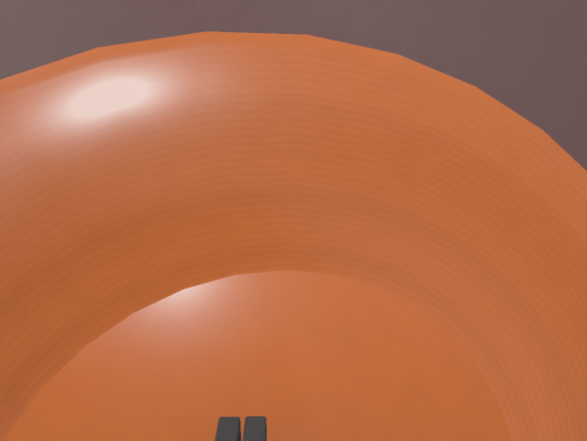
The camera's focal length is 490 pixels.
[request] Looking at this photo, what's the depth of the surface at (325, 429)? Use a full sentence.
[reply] Measured from the camera, the surface at (325, 429) is 127 mm away.
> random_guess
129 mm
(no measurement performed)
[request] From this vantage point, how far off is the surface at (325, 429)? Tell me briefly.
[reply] The surface at (325, 429) sits 127 mm from the camera.
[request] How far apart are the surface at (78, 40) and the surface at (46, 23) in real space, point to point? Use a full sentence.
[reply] The segment joining the surface at (78, 40) and the surface at (46, 23) has a length of 8 mm.
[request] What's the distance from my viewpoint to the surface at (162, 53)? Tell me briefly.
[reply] The scene depth at the surface at (162, 53) is 100 mm.
